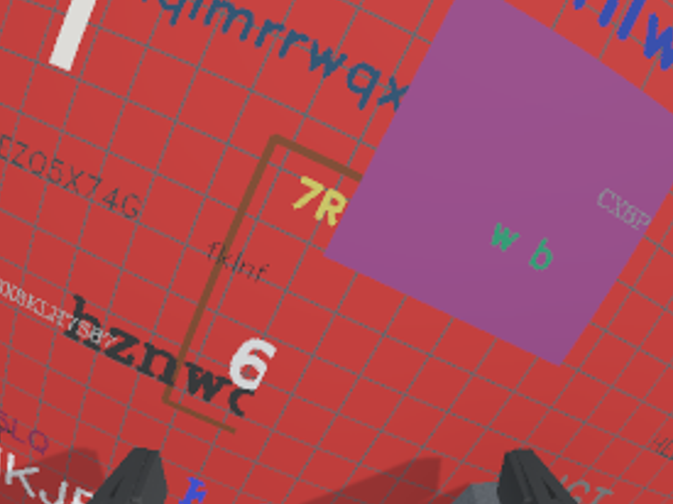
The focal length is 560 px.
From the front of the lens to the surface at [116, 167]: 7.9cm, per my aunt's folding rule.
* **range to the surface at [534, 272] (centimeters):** 8.3
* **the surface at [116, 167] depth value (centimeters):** 7.9
